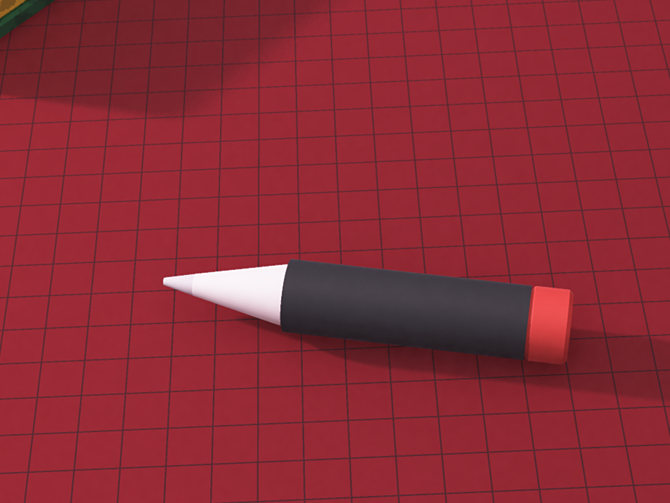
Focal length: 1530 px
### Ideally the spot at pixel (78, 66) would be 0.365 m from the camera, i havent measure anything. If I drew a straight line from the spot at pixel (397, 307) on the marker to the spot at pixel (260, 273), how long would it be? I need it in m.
0.036 m

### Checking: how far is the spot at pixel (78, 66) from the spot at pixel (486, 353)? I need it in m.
0.165 m

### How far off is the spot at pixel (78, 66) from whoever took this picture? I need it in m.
0.466 m

